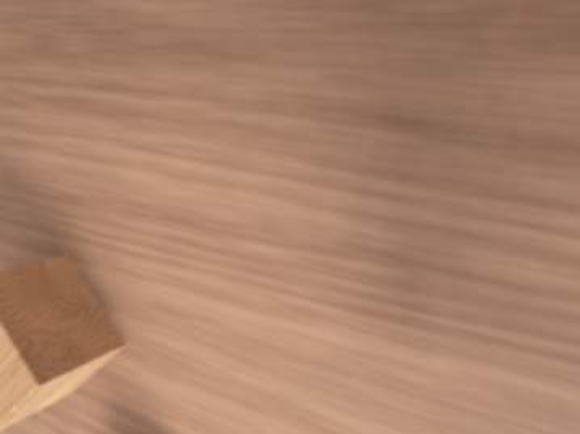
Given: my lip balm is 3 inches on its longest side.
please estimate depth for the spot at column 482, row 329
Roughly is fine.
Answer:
The spot at column 482, row 329 has a depth from the camera of 6 inches.
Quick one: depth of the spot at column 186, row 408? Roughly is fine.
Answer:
The spot at column 186, row 408 has a depth from the camera of 7 inches.
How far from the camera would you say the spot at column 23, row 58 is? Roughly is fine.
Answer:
The spot at column 23, row 58 is at a depth of 8 inches.
